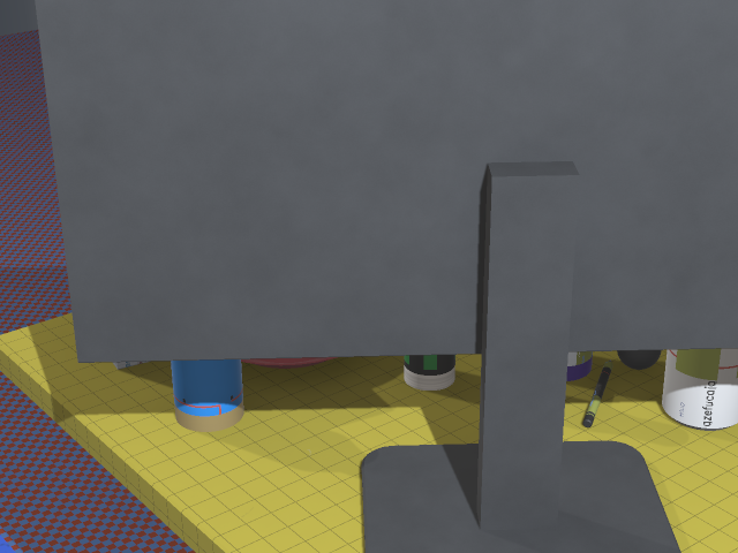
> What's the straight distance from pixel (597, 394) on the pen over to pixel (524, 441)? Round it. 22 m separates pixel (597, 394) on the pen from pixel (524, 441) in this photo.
22 m can't be right. It looks like about 22 cm.
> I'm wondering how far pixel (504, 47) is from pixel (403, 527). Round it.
35 cm
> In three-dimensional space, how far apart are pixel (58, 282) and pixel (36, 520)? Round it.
104 cm
